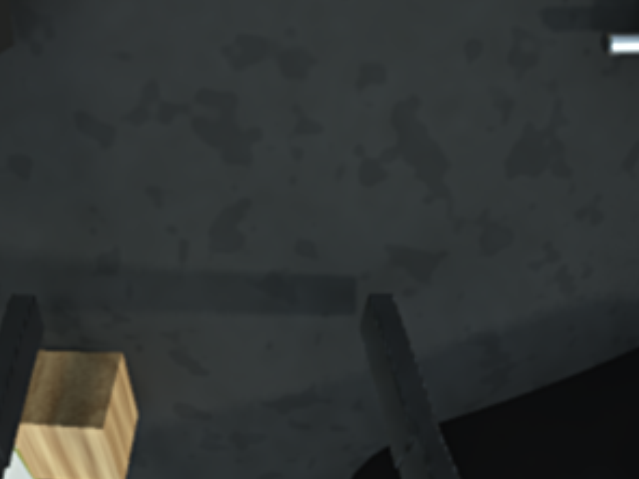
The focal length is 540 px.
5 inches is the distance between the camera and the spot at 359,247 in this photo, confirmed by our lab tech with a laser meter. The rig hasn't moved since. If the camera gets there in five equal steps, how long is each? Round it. That would be 1 inch.
